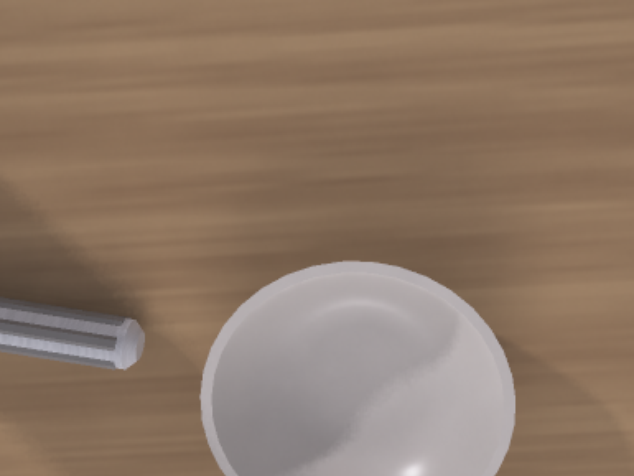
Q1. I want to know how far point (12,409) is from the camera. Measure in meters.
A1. 0.256m

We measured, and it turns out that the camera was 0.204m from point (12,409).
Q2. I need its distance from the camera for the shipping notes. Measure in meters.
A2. 0.204m

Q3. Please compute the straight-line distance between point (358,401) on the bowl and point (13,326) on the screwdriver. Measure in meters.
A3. 0.079m

